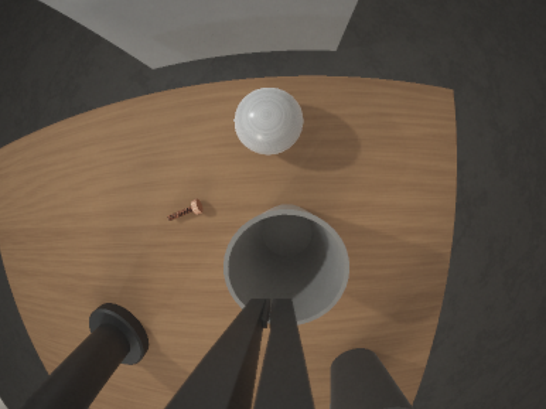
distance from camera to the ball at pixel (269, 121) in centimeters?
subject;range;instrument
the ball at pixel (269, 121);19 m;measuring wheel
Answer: About 19 centimeters, going by the photo. Is 19 m a typo?
